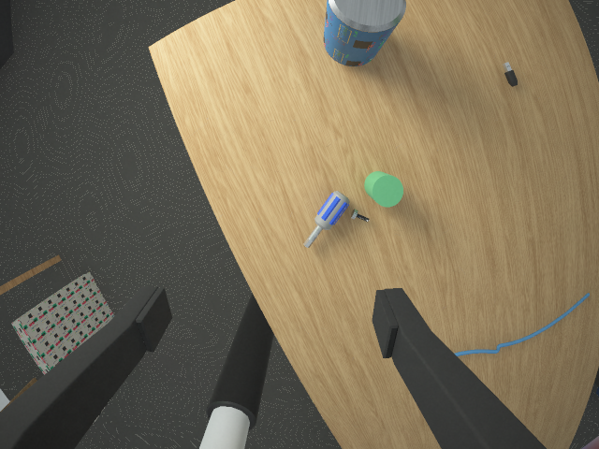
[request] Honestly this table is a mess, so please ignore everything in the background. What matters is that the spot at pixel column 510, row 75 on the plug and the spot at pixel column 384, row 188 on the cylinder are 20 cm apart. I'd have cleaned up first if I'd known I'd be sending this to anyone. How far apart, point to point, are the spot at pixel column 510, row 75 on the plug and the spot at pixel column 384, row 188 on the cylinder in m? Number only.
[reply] 0.2
